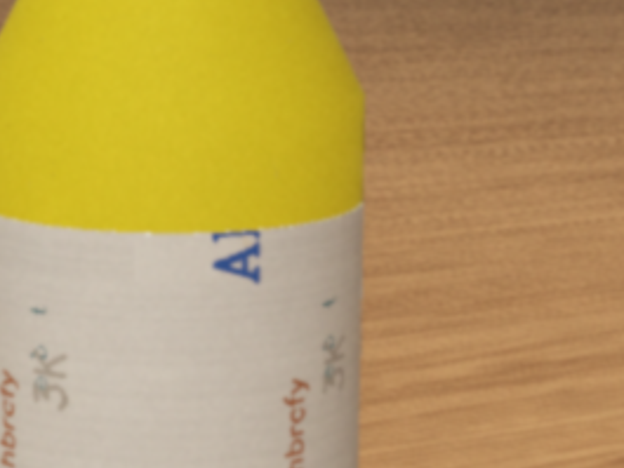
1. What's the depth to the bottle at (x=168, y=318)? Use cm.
The depth at the bottle at (x=168, y=318) is 27.8cm.
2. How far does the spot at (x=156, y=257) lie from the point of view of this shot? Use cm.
The camera sees the spot at (x=156, y=257) at a depth of 27.6cm.
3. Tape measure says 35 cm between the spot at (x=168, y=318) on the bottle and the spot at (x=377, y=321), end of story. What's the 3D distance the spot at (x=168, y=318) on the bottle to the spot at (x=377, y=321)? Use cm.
The direct distance between the spot at (x=168, y=318) on the bottle and the spot at (x=377, y=321) works out to 35cm.
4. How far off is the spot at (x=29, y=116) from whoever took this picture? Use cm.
The range from the camera to the spot at (x=29, y=116) is 27.8cm.
